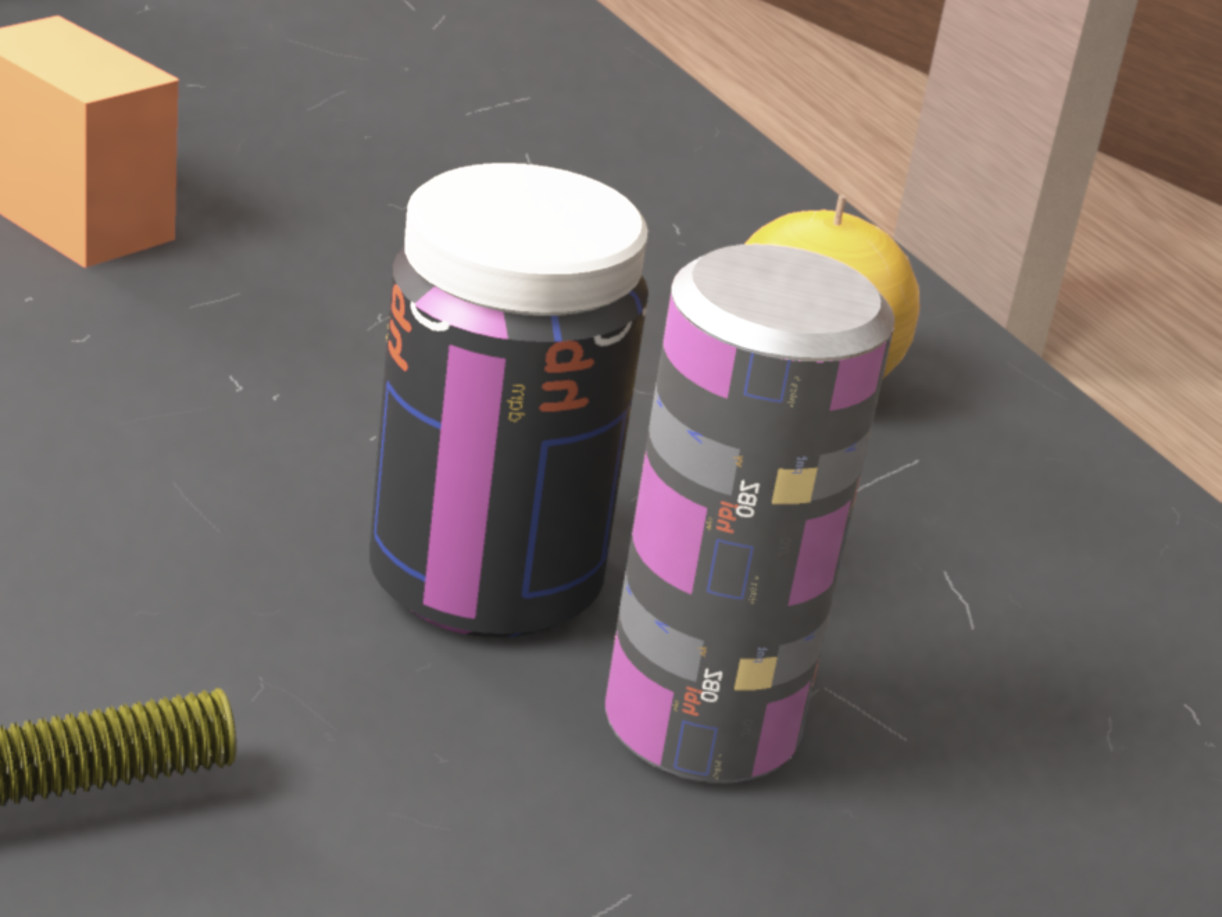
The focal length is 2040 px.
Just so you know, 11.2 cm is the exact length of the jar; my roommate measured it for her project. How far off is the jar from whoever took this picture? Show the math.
Physical span = 11.2 cm, as given
Endpoints: (470, 634), (537, 167)
Span in pixels = √((537 − 470)² + (634 − 167)²) = 472 px
Depth = focal length × physical span / span in pixels = 2040 × 11.2 / 472 = 48.4 cm
